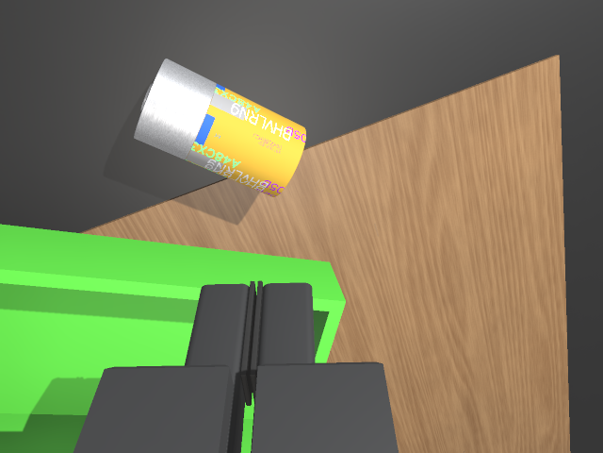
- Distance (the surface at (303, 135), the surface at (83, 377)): 182 mm
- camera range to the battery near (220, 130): 163 mm
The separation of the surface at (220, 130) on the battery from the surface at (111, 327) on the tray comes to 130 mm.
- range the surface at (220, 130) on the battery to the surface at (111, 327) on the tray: 130 mm
